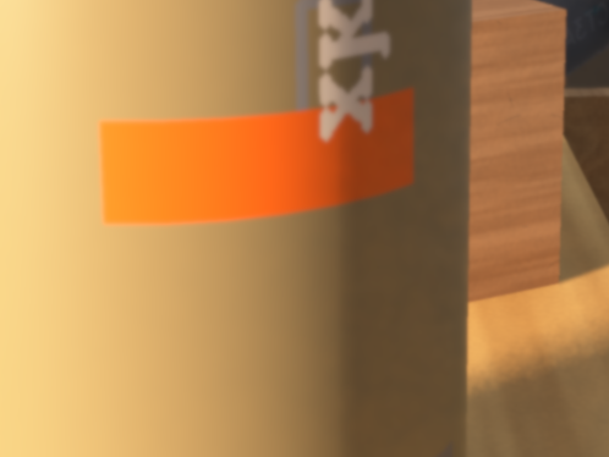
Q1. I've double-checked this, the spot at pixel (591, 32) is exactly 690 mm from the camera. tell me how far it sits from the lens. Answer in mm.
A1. 690 mm

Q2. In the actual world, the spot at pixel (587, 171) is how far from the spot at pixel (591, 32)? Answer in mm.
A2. roughly 229 mm

